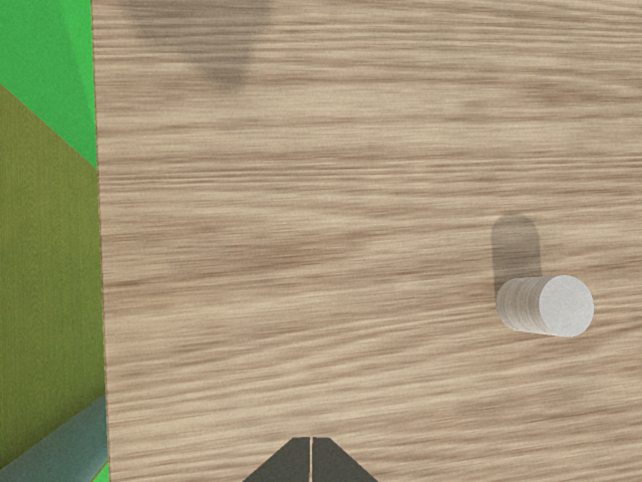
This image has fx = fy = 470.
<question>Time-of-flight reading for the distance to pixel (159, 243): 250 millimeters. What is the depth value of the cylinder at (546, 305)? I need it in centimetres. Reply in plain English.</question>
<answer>It's 24 cm away.</answer>
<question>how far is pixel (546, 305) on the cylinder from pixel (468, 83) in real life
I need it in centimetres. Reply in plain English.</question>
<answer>14.4 cm</answer>
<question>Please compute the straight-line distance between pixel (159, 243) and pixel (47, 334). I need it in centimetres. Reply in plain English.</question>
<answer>37.5 cm</answer>
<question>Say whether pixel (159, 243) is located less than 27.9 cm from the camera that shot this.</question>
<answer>Yep.</answer>
